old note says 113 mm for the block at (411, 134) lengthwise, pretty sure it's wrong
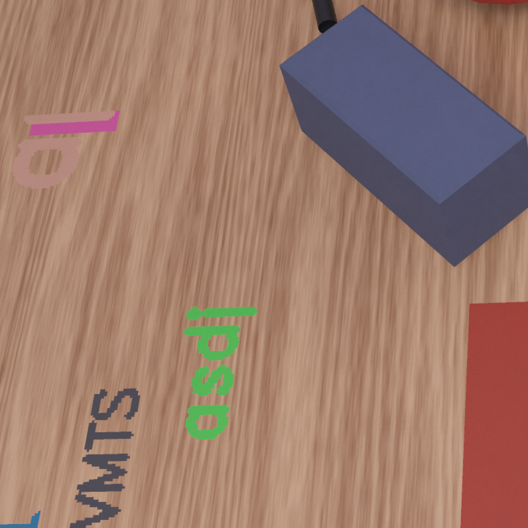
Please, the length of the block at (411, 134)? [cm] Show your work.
Distance from the camera ≈ 43.2 cm
Edge pixels: (311, 41), (511, 220)
Span in the image = sqrt((511 - 311)^2 + (220 - 41)^2) = 268 px
Focal length ≈ 1580 px
Actual span = distance from the camera * span in the image / focal length = 43.2 * 268 / 1580 = 7.3 cm
